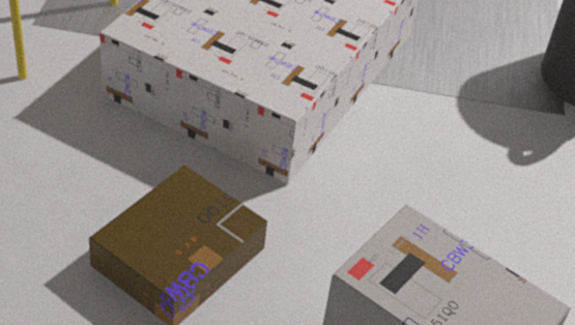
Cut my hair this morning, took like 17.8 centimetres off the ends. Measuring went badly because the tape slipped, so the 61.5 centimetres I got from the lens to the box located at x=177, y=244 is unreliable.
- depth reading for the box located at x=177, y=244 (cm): 64.2
